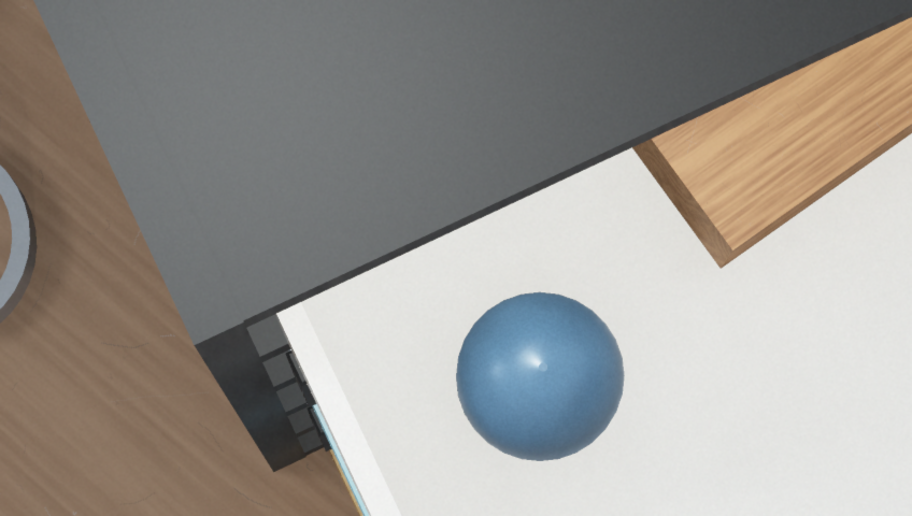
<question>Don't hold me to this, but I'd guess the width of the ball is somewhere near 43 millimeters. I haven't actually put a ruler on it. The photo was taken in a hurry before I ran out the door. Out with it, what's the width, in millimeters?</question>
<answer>51 millimeters</answer>
